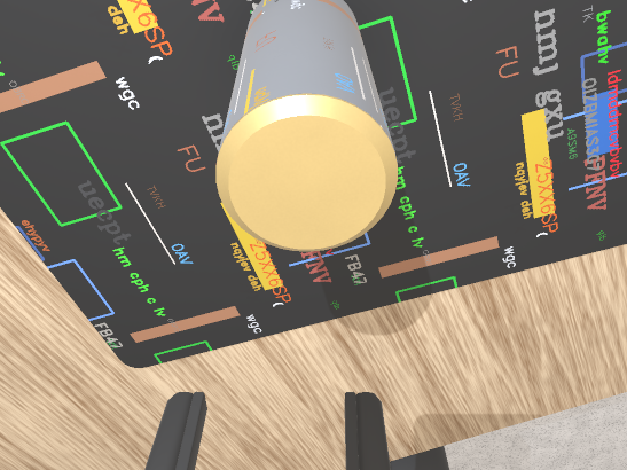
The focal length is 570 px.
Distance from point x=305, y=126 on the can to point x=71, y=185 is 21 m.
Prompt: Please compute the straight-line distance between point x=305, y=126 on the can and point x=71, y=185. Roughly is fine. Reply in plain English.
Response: 21 m can't be right. It looks like about 21 cm.

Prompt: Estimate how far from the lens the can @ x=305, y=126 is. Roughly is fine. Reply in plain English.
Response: Roughly 15 cm from the viewpoint.

